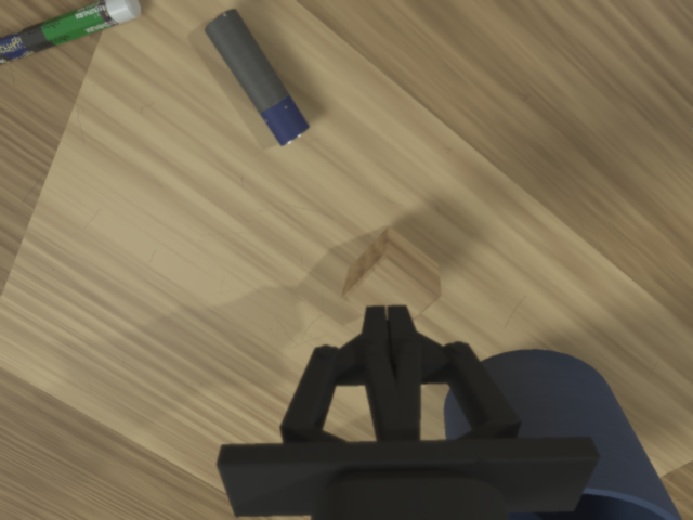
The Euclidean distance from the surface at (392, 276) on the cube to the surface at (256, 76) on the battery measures 9 centimeters.
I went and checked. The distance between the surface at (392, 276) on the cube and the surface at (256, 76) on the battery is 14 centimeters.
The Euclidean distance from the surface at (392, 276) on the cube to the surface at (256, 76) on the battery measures 14 centimeters.
